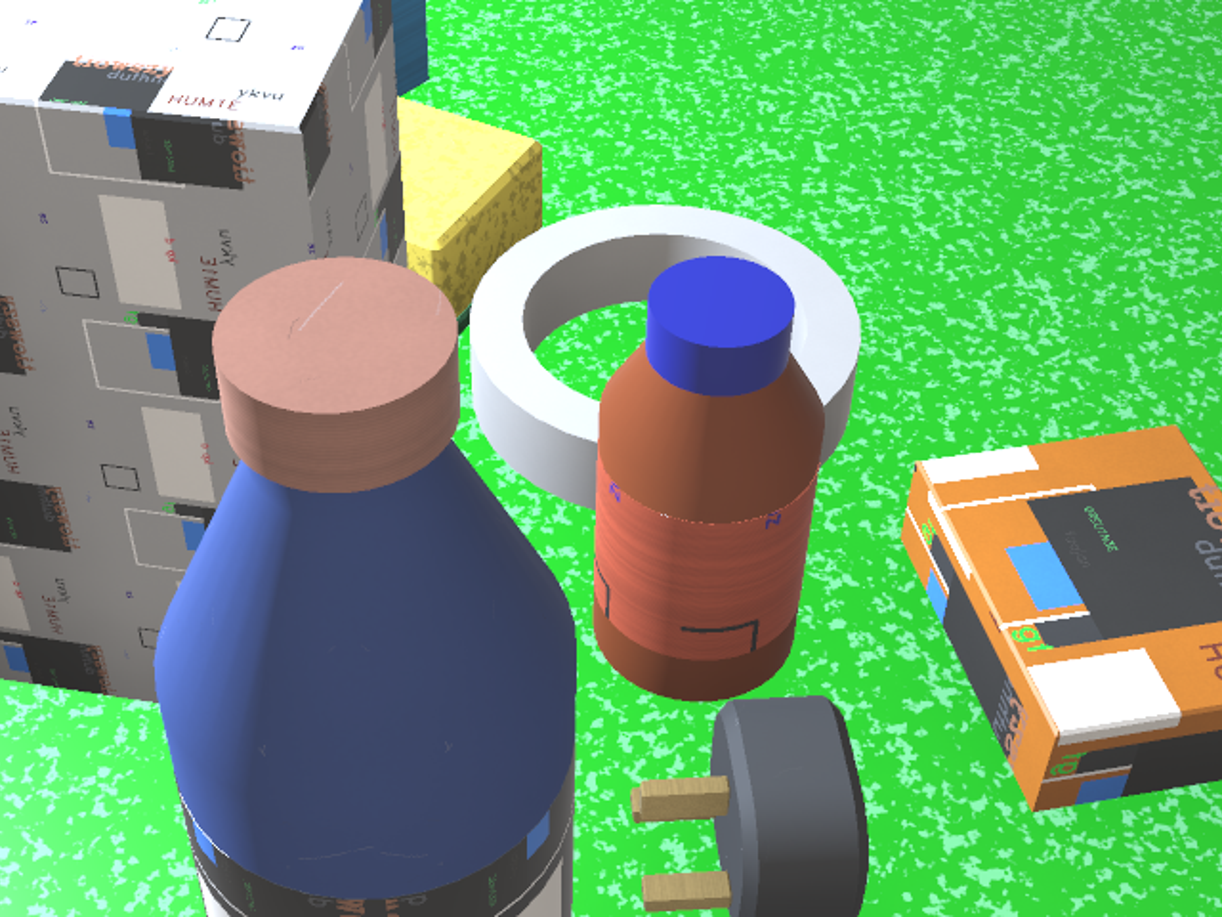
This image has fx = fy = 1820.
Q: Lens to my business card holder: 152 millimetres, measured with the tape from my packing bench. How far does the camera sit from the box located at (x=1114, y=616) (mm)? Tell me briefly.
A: Around 404 millimetres.
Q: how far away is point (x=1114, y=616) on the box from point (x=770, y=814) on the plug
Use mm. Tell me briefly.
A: Approximately 103 millimetres.
